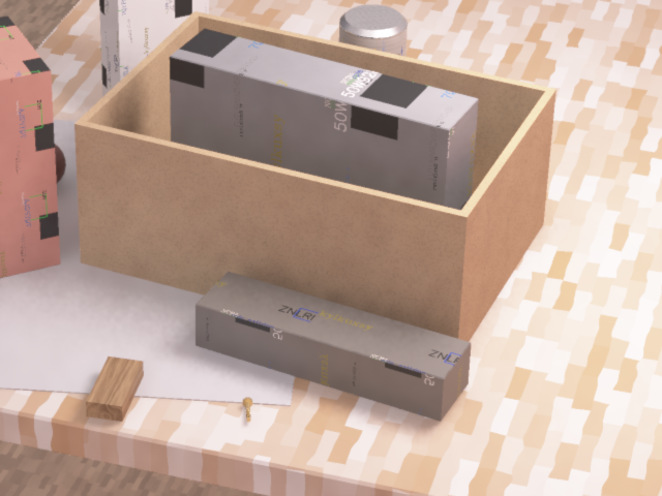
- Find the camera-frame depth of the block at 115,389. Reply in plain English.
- Along the camera's viewing axis, the block at 115,389 is 4.8 ft out.
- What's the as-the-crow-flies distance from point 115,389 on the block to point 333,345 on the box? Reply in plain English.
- Between point 115,389 on the block and point 333,345 on the box, the distance is 0.5 ft.
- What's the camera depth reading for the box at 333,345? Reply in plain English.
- The scene depth at the box at 333,345 is 4.8 ft.
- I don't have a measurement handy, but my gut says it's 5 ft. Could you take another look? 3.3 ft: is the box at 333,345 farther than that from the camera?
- yes
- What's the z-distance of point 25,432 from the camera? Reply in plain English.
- The scene depth at point 25,432 is 4.8 ft.
